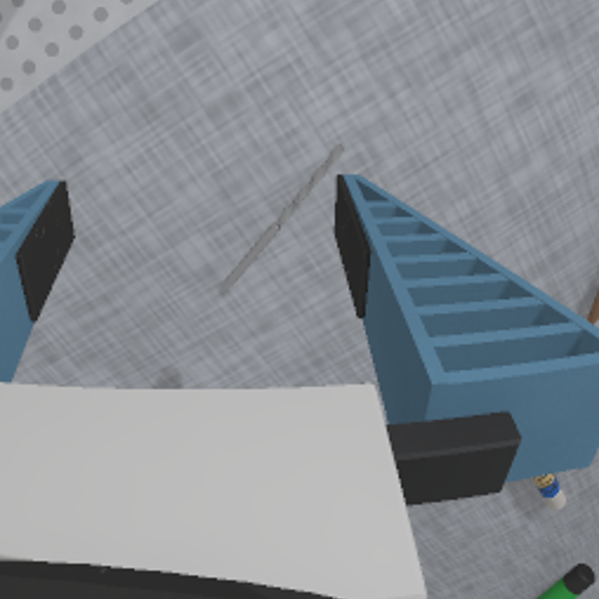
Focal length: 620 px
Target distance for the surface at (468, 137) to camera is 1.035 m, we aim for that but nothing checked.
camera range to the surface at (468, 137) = 0.184 m
